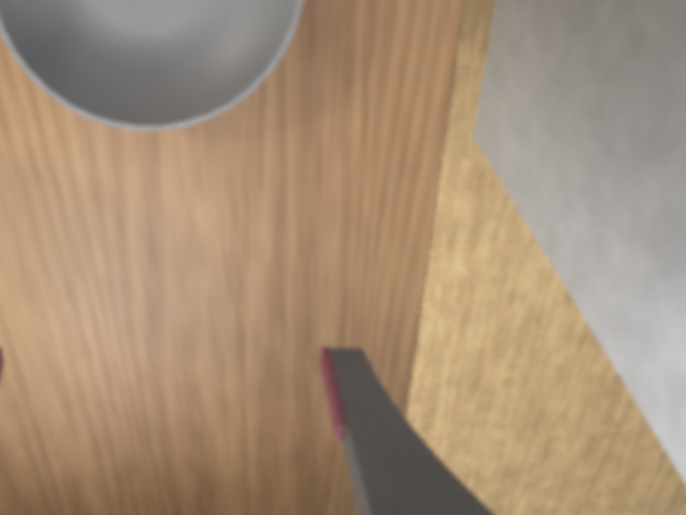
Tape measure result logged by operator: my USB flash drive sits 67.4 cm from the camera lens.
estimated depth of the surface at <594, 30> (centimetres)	104
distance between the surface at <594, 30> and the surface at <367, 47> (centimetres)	70.3
